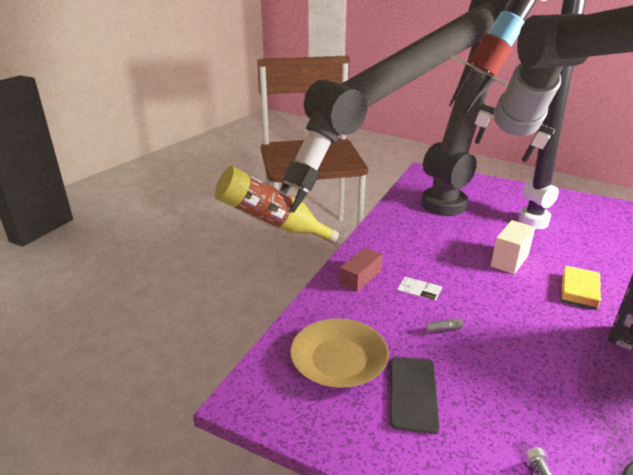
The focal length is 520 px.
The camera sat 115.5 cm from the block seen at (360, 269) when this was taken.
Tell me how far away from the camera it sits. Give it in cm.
115.5
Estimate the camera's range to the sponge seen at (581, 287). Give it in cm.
112.8
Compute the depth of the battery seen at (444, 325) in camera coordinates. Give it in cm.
103.4
